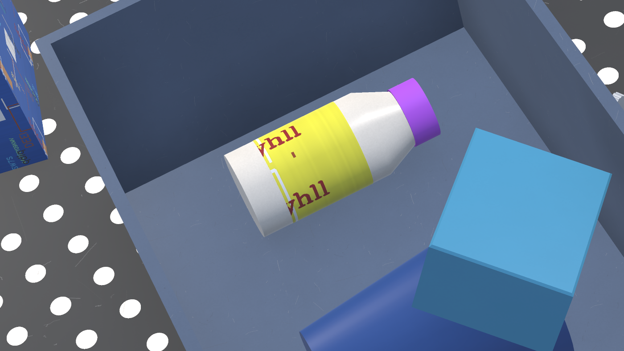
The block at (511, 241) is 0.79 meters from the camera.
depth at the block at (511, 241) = 0.79 meters
